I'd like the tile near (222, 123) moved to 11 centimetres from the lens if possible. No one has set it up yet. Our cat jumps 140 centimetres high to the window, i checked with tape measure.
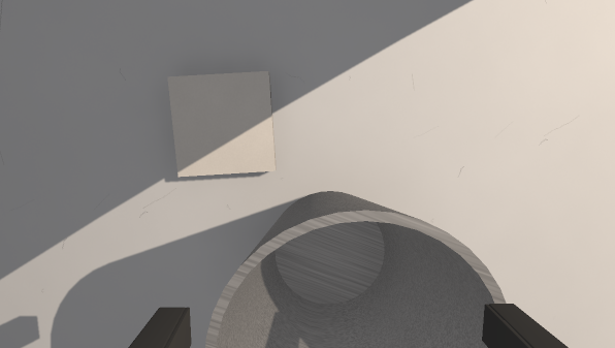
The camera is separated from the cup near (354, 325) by 20 centimetres.
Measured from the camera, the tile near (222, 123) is 20 centimetres away.
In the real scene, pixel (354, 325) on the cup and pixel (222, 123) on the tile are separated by 11 centimetres, point to point.
